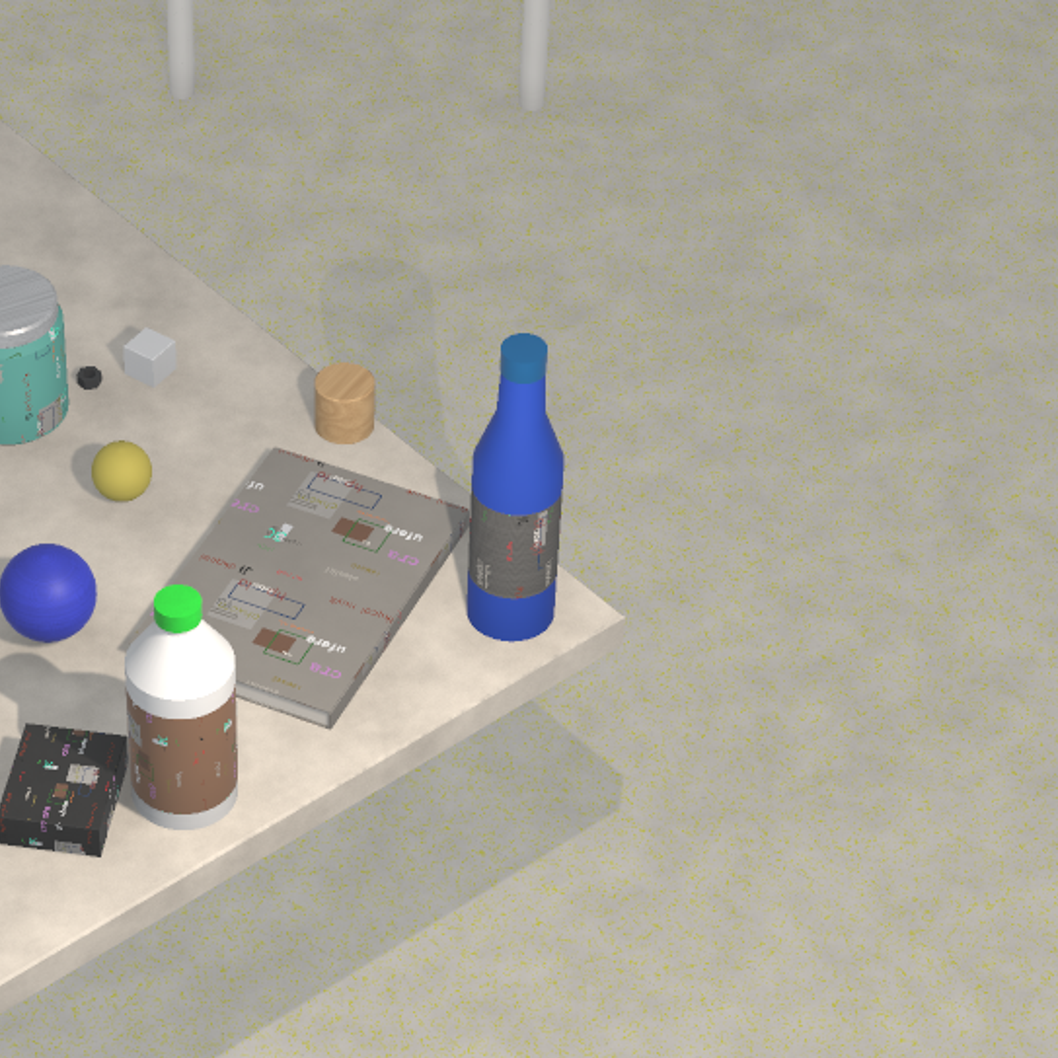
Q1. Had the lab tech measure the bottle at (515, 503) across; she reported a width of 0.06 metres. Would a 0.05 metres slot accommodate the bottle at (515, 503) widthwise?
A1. no

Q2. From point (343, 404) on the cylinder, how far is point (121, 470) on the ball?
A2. 0.17 metres

